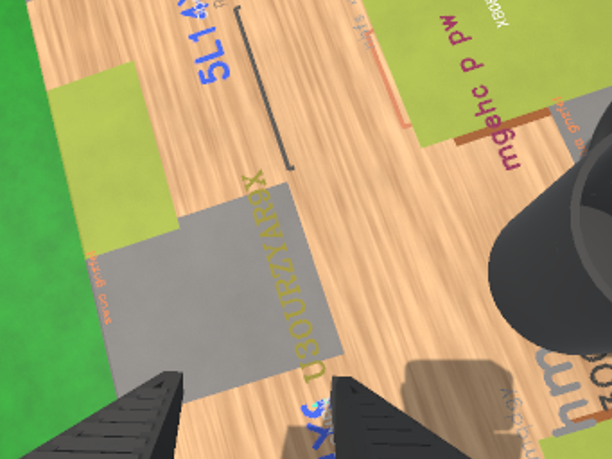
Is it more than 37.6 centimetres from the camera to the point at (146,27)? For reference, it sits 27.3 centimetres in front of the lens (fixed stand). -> No.
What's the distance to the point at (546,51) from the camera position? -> About 25.9 centimetres.
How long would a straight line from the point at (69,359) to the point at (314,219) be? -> About 59.9 centimetres.
